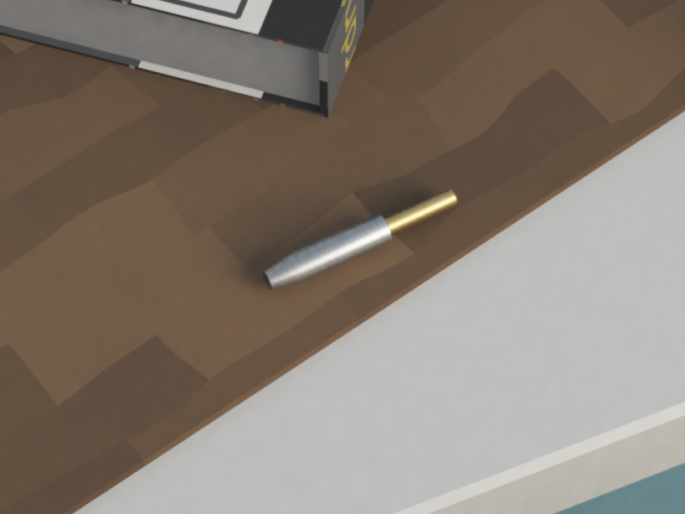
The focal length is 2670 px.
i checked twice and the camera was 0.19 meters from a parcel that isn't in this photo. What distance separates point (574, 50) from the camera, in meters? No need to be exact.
~0.62 meters
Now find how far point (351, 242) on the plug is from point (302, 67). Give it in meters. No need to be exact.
~0.04 meters
